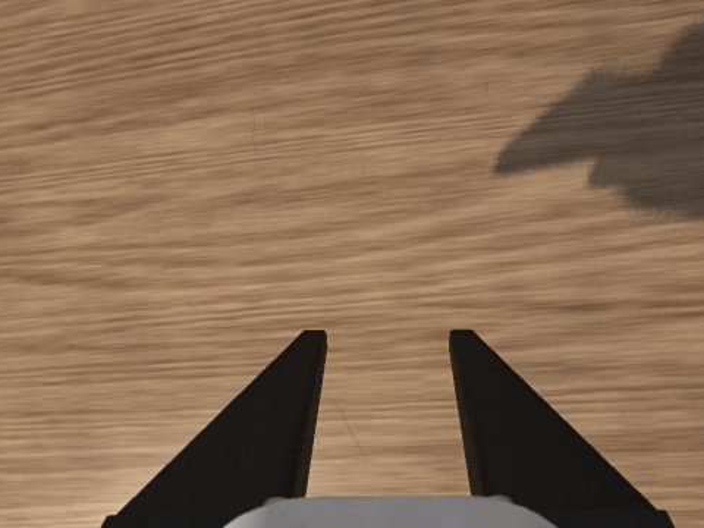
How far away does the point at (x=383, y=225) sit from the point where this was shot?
0.21 metres

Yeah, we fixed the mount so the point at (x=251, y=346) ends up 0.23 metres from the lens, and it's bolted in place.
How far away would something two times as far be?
0.46 metres

